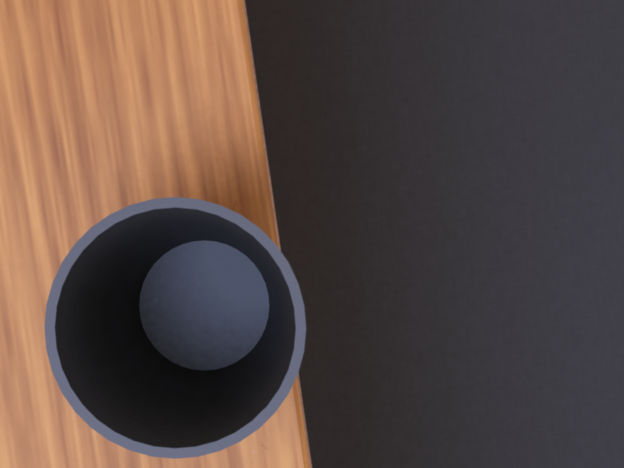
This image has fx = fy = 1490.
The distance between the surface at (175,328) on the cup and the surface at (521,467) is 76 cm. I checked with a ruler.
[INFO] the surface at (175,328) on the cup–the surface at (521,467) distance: 76 cm
